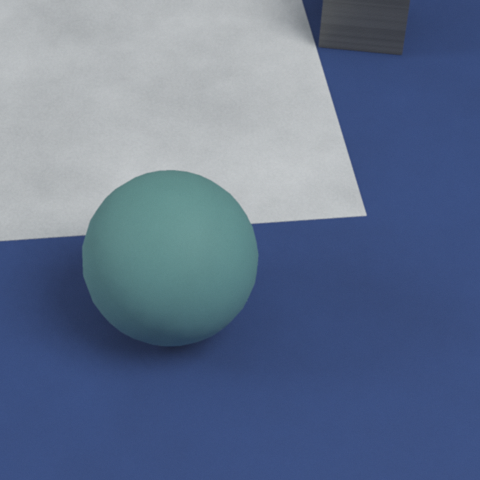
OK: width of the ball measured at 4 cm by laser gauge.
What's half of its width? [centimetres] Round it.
2
